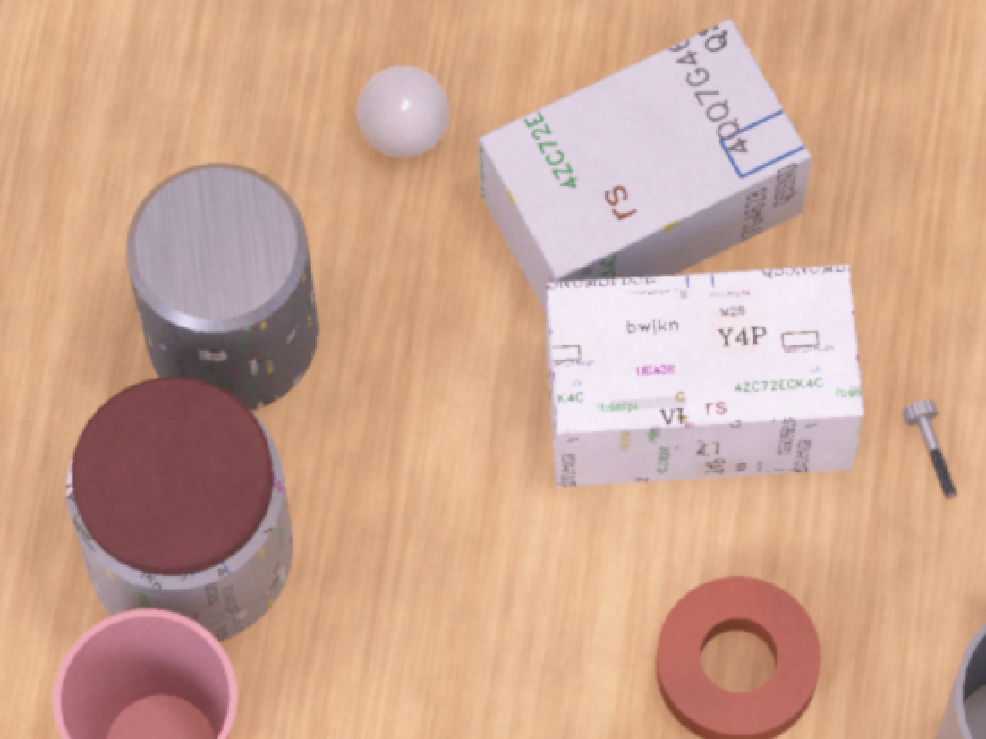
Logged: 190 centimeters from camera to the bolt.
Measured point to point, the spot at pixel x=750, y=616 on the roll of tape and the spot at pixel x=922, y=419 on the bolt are 12 centimeters apart.
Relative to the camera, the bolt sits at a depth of 190 centimeters.
